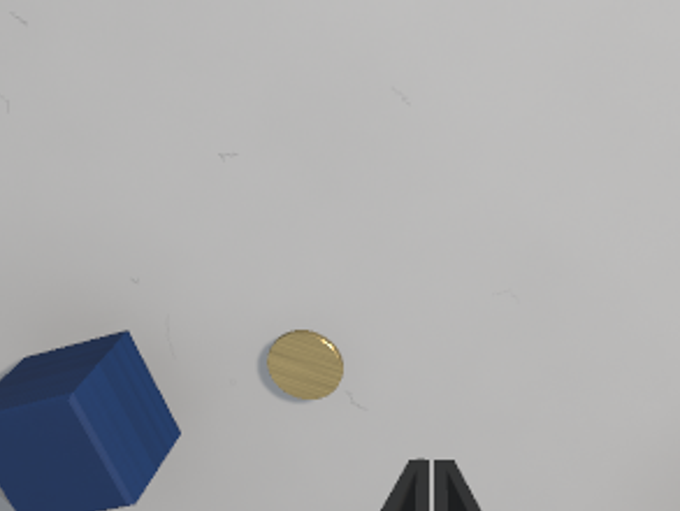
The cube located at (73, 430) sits 8.4 inches from the camera.
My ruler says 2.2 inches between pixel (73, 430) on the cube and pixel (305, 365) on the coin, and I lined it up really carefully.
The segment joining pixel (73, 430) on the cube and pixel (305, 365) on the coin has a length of 2.2 inches.
